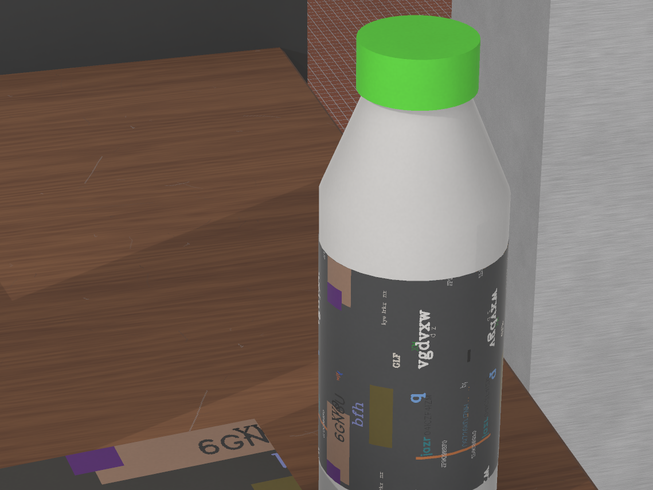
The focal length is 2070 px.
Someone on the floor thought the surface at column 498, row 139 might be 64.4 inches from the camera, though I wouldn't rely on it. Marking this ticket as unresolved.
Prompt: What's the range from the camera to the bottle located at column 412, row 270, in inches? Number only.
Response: 19.7

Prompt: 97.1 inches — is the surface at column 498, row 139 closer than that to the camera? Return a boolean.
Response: true

